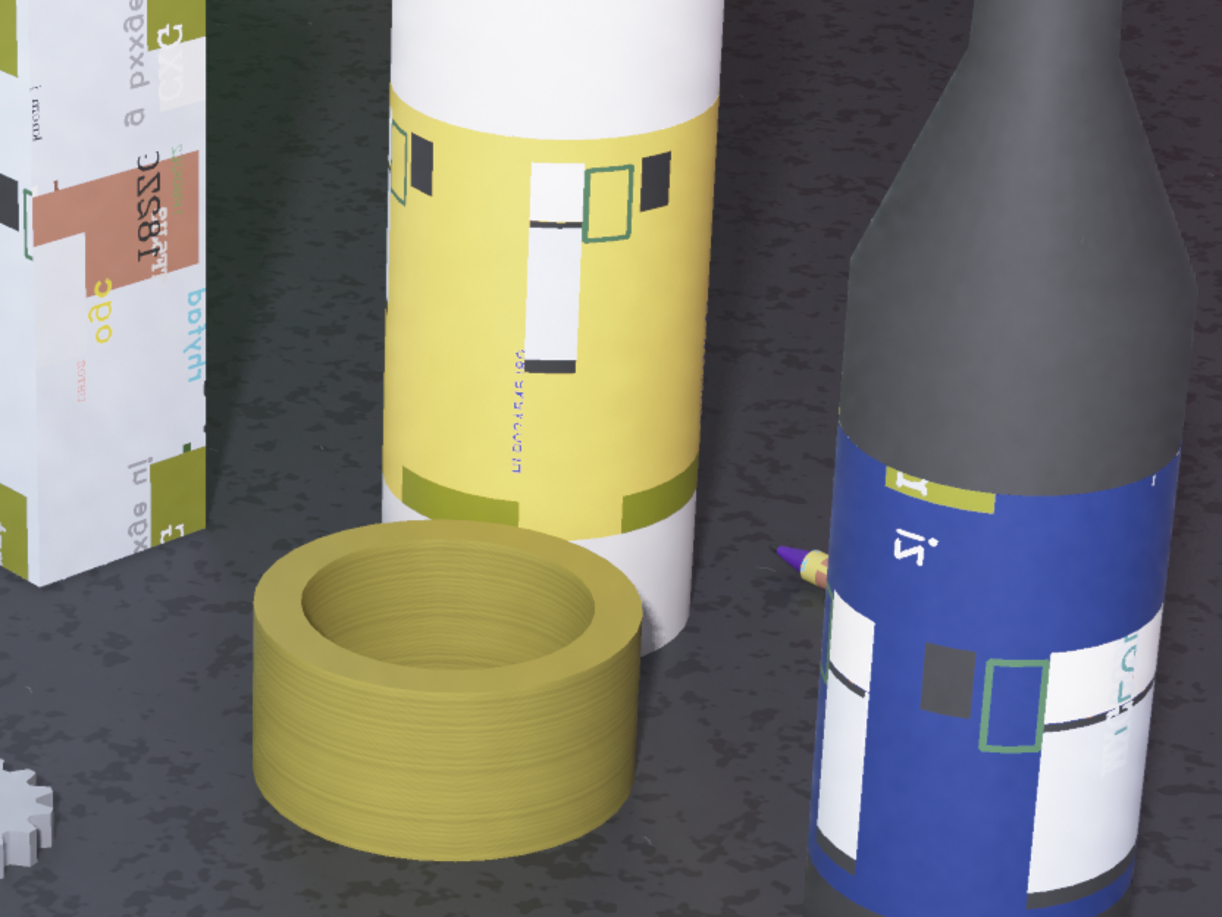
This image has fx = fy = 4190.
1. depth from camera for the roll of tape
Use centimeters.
104.2 cm.
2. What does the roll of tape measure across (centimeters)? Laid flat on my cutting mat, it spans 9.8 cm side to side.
9.8 cm.
